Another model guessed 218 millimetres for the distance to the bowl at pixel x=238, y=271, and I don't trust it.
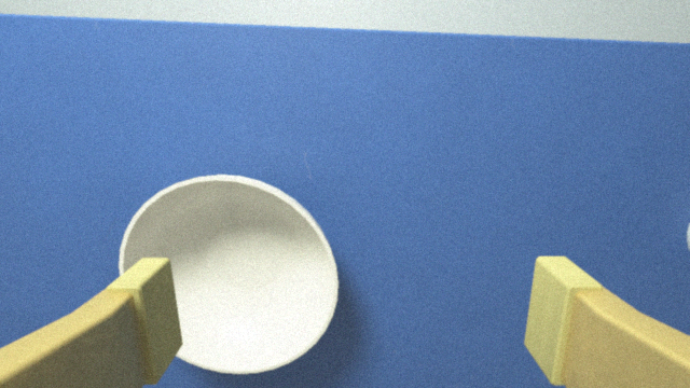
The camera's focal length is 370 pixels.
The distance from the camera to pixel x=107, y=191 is 327 millimetres.
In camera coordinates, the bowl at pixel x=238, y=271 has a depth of 340 millimetres.
